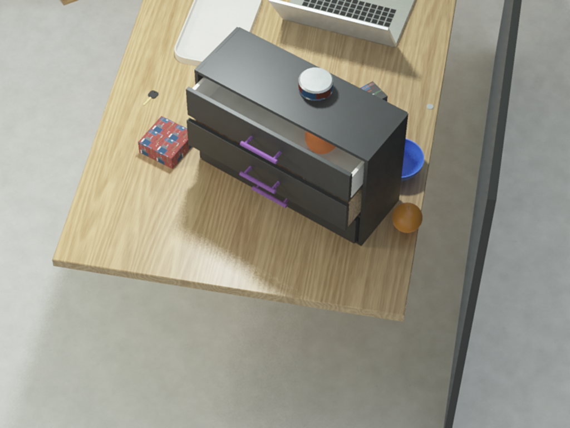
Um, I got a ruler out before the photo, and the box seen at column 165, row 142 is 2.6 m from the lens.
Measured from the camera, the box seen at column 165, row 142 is 2.6 m away.
